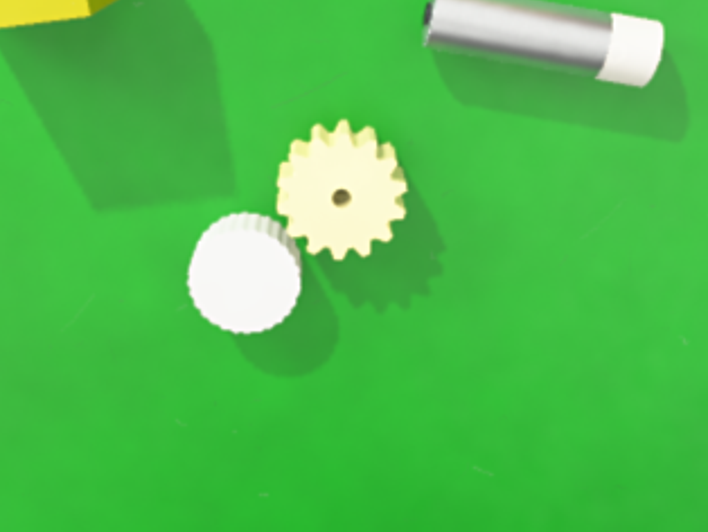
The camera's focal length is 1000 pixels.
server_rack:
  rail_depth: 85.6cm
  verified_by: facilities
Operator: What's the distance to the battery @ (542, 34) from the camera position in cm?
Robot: approximately 28.4cm
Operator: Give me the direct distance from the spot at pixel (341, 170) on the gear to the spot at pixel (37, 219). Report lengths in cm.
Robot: approximately 10.1cm
